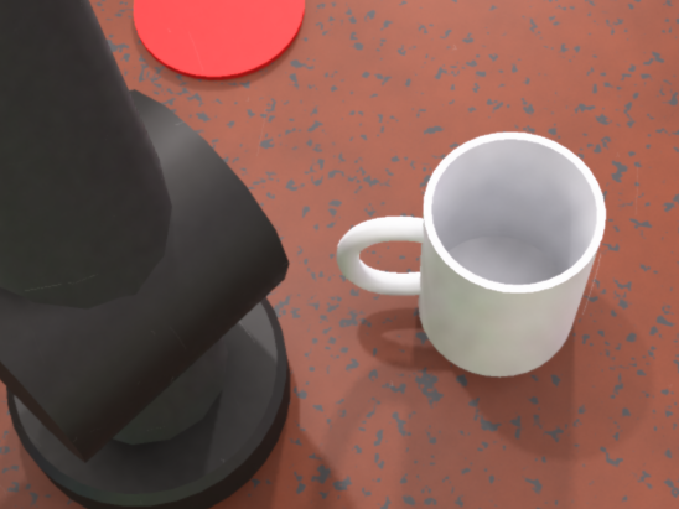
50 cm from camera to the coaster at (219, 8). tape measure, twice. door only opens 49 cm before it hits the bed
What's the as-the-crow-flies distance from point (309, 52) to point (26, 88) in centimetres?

24.8

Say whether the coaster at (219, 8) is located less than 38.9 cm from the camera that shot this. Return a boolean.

False

